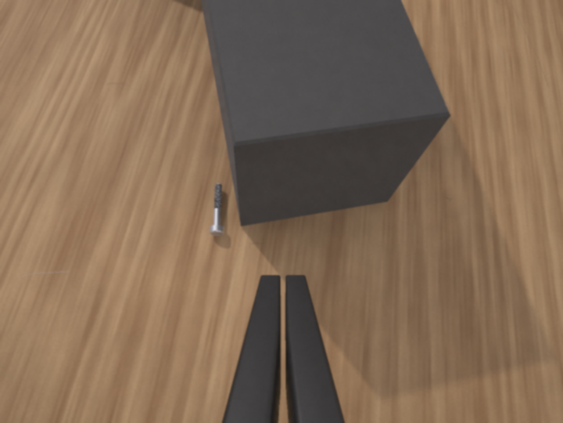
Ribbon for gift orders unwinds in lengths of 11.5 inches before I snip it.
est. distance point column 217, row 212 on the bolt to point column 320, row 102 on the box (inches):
2.6
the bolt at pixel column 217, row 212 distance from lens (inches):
6.4
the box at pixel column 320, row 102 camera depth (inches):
4.5
